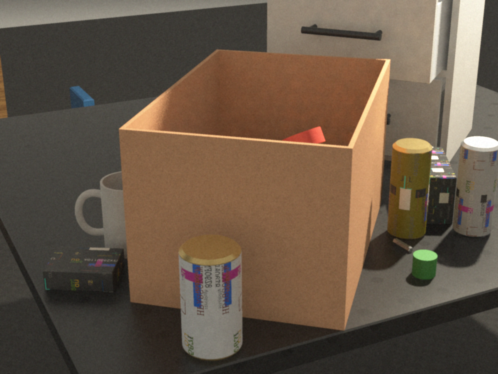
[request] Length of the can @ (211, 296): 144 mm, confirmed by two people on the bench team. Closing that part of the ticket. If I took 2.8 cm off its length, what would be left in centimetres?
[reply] 11.6 cm
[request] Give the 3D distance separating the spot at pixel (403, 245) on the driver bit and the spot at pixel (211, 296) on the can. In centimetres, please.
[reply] 39.9 cm
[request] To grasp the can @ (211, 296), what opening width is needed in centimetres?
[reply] 7 cm
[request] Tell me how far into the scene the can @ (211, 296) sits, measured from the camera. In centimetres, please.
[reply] 94.4 cm
